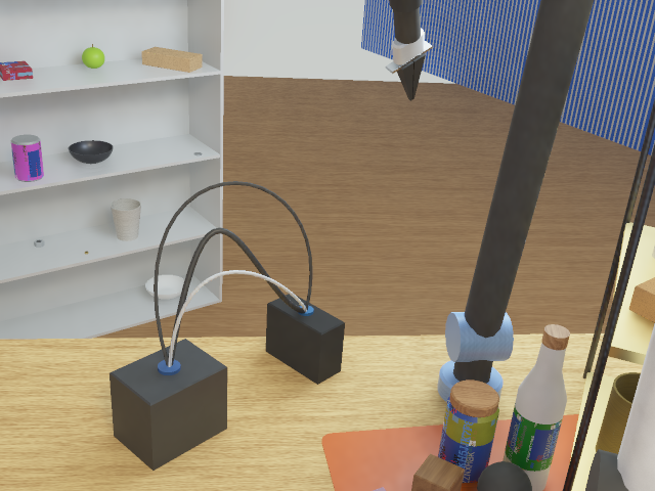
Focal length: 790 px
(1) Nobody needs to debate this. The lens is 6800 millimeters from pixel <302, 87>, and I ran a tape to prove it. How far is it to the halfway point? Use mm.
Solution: 3400
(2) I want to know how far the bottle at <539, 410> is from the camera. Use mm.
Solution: 1300
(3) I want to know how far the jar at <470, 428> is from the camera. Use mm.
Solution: 1332
